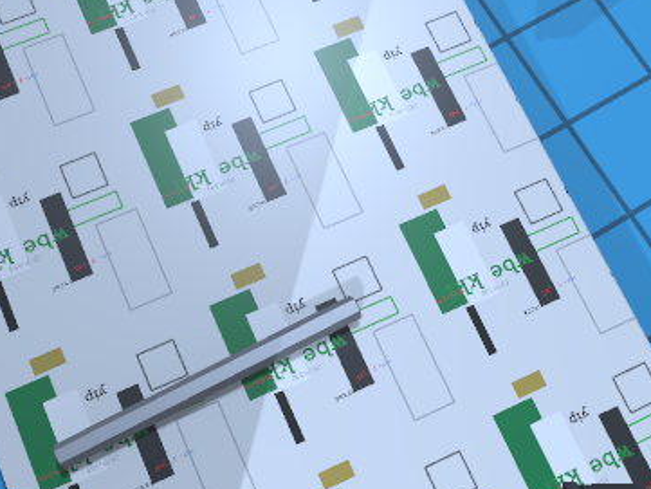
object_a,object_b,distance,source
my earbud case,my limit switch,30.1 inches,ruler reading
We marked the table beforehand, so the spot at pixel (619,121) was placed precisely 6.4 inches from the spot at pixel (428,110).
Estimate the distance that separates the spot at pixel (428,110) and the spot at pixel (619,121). 6.4 inches
